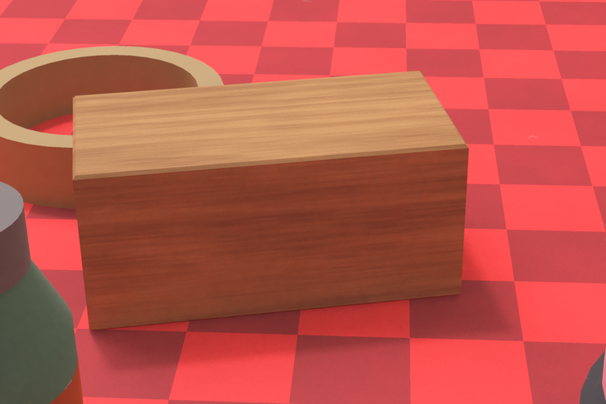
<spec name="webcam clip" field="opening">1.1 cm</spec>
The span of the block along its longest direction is 11 cm.
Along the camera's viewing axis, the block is 36 cm out.
